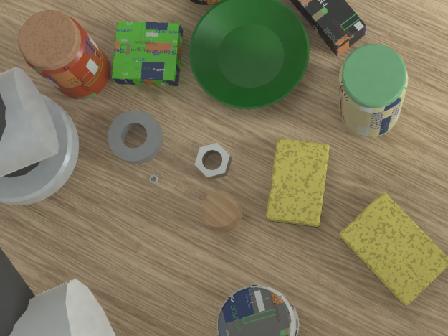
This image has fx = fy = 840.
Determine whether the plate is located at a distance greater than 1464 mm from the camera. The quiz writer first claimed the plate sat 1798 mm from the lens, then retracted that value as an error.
Nope
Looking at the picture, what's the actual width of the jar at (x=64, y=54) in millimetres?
About 68 mm
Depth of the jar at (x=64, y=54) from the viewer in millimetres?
About 932 mm
